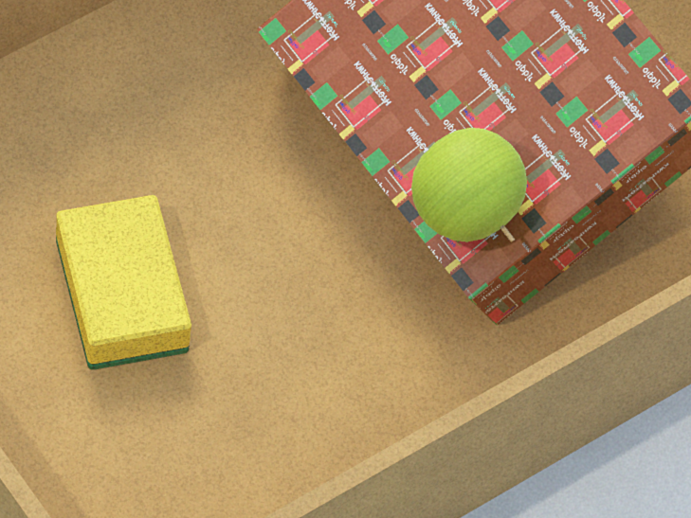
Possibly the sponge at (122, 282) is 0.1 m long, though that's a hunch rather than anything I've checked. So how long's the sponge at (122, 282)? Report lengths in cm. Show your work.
Distance ≈ 230.7 cm
Endpoints: (103, 204), (143, 360)
Size in pixels = sqrt((143 - 103)^2 + (360 - 204)^2) = 161 px
Focal length ≈ 4110 px
Real size = distance * size in pixels / focal length = 230.7 * 161 / 4110 = 9.0 cm
